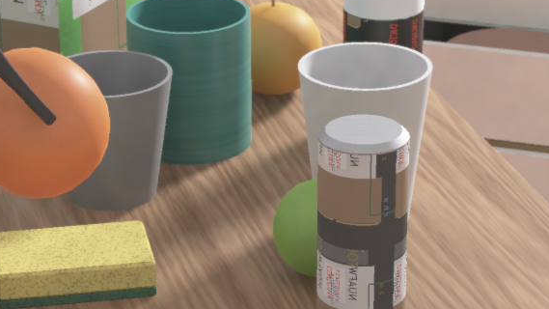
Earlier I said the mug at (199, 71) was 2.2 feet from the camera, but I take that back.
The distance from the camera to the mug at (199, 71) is 4.8 feet.
